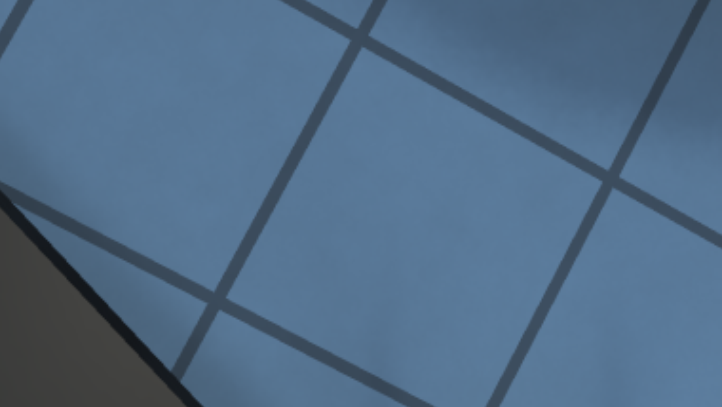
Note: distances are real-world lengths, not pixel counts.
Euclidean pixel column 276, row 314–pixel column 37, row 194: 3 centimetres
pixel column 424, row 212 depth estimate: 10.4 centimetres
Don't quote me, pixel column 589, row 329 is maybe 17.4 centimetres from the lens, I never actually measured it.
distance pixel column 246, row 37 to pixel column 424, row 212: 2.9 centimetres
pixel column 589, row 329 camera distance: 10.6 centimetres
